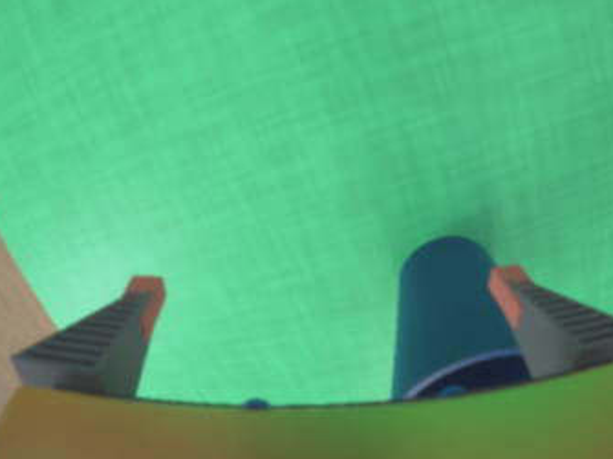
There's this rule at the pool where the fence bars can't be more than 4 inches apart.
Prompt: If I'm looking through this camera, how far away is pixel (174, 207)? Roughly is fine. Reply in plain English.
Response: That's 10 inches.

